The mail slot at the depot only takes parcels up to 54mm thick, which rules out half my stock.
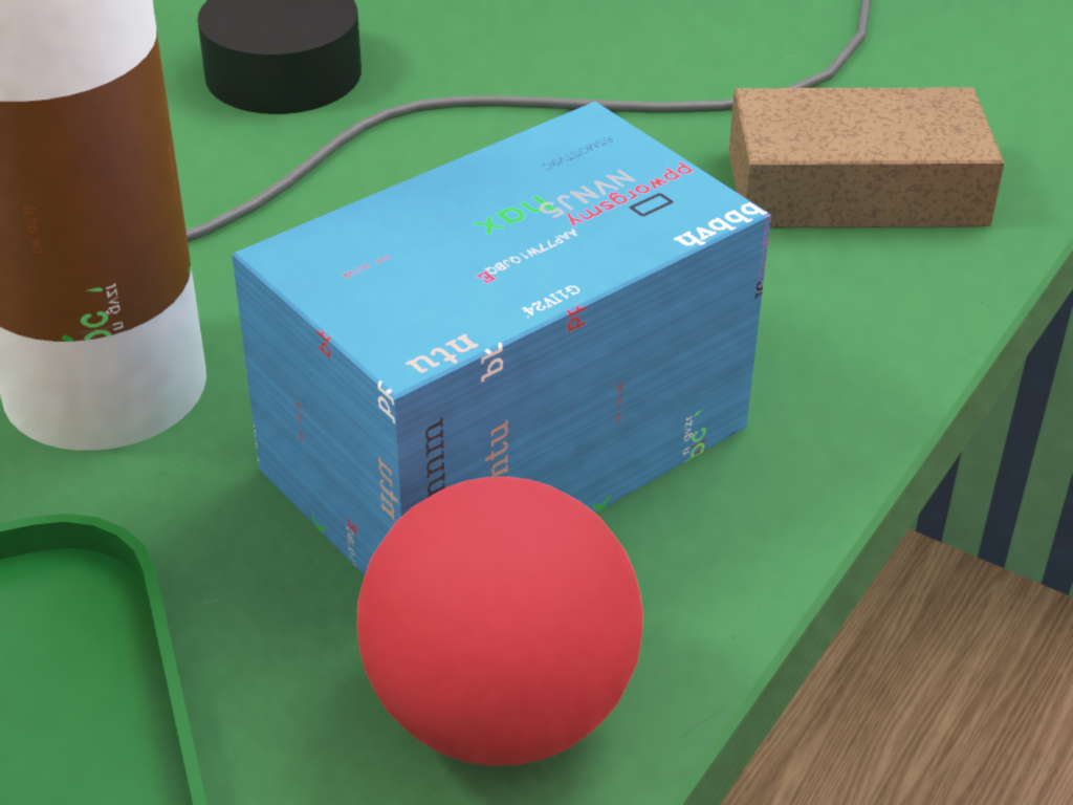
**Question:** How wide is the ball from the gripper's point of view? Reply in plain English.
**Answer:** Close to 65mm.

